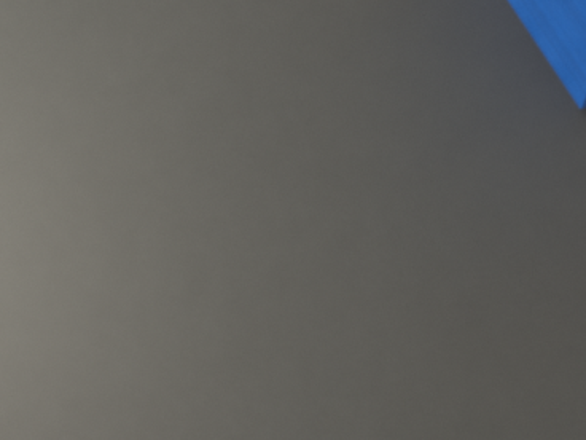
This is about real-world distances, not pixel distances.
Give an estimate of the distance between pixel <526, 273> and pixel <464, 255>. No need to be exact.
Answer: Around 0.01 m.
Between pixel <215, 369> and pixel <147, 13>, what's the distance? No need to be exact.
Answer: Roughly 0.07 m.
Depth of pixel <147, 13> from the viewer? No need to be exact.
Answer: I'd estimate 0.17 m.
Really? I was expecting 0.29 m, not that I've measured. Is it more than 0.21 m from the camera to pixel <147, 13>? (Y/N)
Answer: N
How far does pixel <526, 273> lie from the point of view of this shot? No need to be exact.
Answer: Around 0.14 m.
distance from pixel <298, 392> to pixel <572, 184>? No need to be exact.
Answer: The distance is about 0.06 m.
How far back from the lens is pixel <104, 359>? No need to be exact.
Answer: Depth: 0.14 m.
